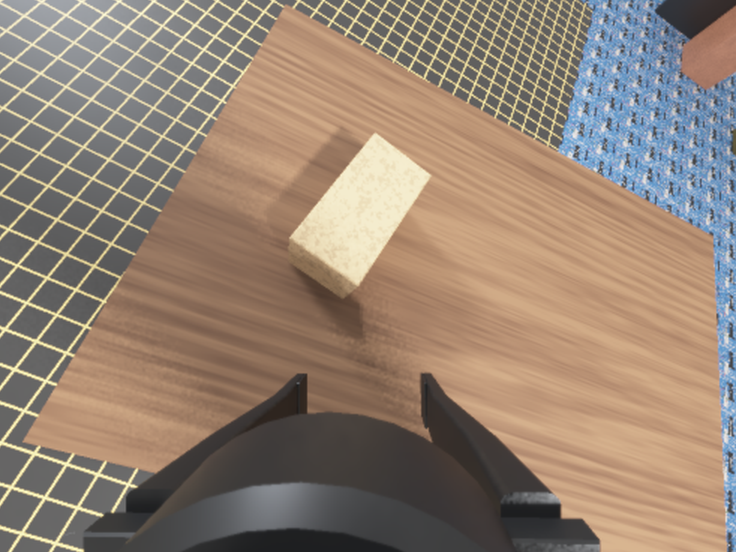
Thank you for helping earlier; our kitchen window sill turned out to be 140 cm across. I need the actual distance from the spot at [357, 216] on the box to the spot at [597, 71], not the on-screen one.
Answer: 239 cm
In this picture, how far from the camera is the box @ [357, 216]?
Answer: 17.7 cm
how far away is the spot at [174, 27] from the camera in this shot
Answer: 22.7 cm
